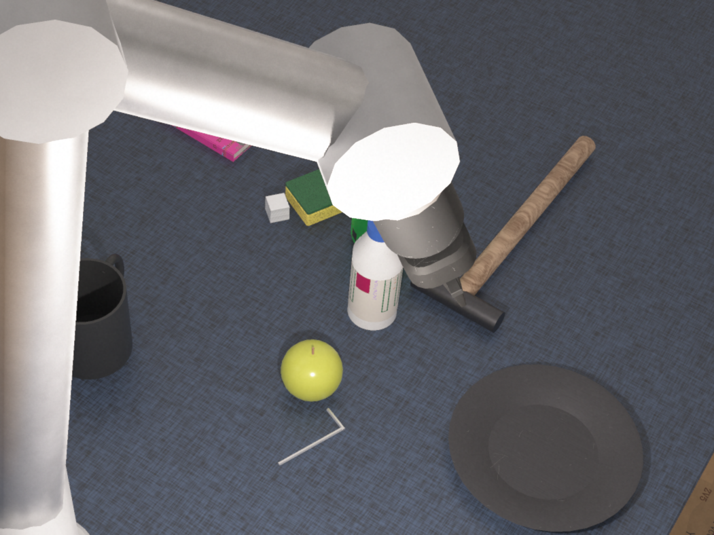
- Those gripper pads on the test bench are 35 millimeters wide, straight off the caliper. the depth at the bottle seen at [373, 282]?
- 1453 millimeters
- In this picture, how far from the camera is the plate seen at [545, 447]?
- 1431 millimeters
